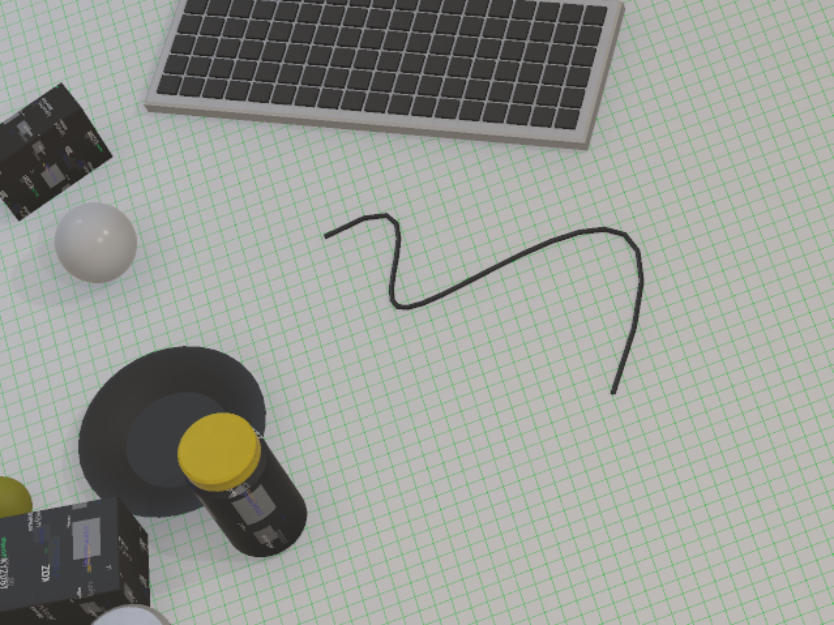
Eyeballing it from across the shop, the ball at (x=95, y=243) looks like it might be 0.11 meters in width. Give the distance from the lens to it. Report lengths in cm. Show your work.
Real span: about 5.8 cm
Edges: (55, 242), (136, 242)
Span in the image = 136 - 55 = 81 px
Focal length: about 2900 px
Depth = focal length * real span / span in the image = 2900 * 5.8 / 81 = 207.7 cm
